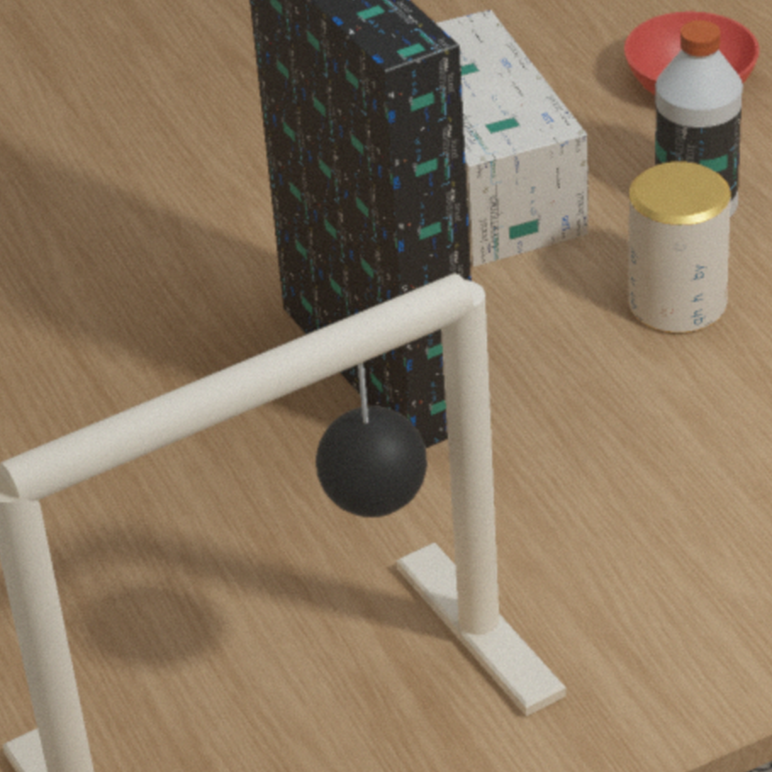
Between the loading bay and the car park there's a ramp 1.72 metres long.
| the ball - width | 0.06 metres. |
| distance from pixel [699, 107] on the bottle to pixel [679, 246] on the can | 0.14 metres. |
